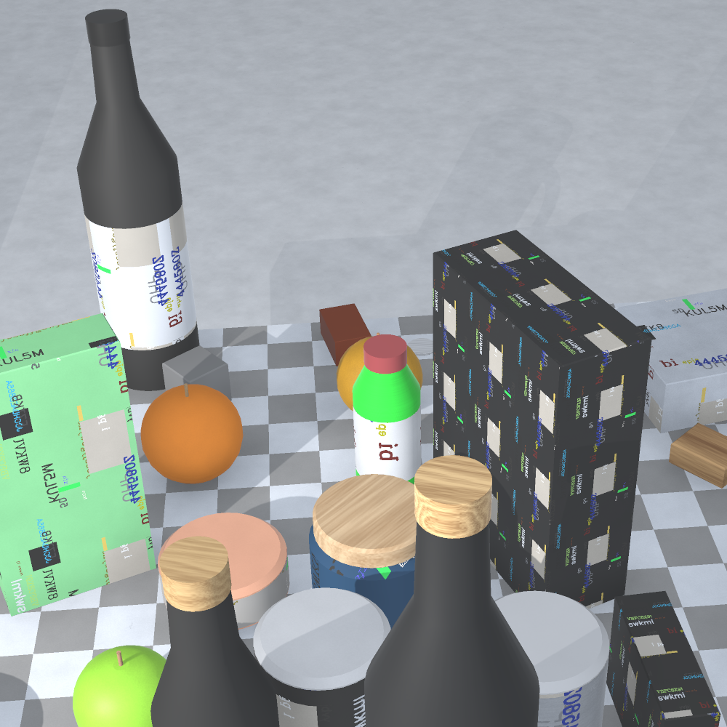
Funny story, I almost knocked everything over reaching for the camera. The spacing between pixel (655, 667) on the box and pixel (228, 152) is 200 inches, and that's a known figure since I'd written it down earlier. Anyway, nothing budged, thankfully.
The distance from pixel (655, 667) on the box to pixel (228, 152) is 200 inches.
